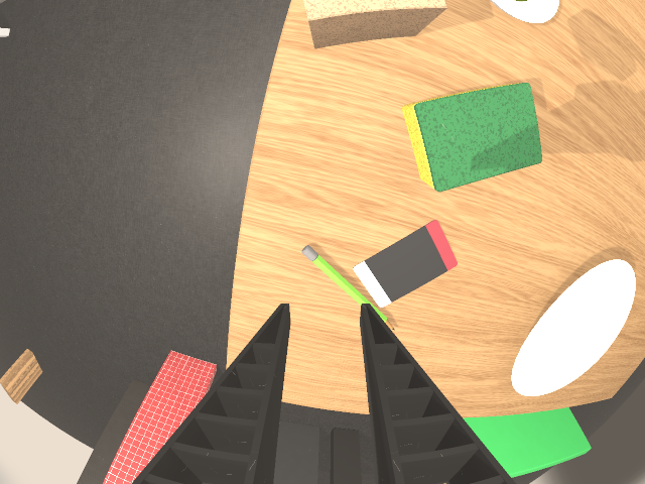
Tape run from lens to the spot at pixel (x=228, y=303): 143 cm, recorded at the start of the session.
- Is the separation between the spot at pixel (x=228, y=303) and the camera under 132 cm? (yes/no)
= No.
